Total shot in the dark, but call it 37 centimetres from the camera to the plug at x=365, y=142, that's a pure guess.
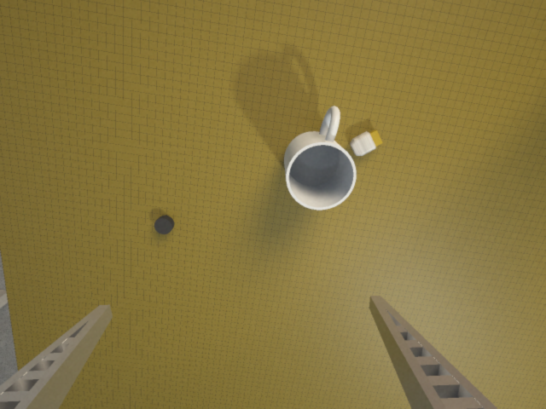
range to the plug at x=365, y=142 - 42.1 centimetres
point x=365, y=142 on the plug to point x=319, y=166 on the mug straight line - 6.7 centimetres
